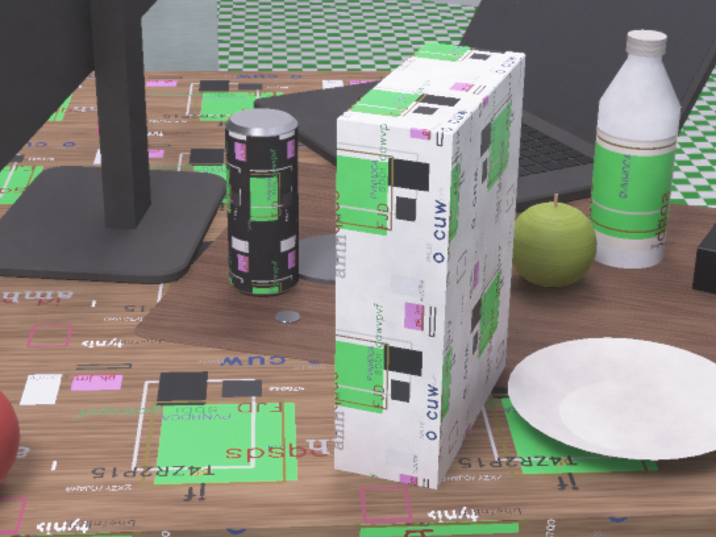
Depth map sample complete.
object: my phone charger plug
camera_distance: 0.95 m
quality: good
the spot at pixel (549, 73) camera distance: 1.44 m
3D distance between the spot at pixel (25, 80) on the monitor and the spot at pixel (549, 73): 0.646 m
